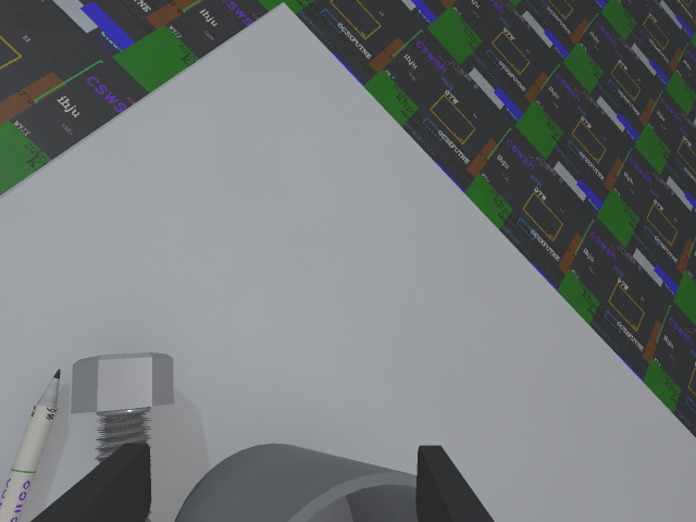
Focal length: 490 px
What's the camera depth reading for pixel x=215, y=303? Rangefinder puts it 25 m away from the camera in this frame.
It looks closer to 0.23 m, so I'd double-check that 25 m.

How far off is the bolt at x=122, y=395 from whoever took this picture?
Estimated at 0.177 m.

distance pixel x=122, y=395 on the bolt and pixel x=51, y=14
They're about 0.96 m apart.

